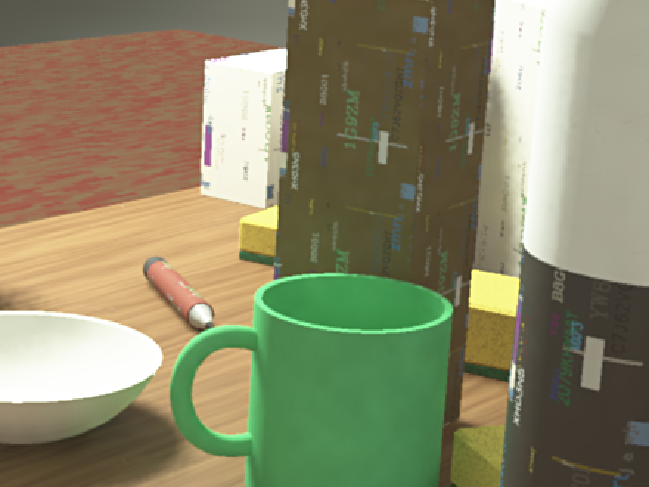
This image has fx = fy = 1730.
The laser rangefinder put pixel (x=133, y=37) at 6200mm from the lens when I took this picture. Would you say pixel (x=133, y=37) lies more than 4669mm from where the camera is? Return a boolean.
true
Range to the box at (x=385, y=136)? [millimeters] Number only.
697
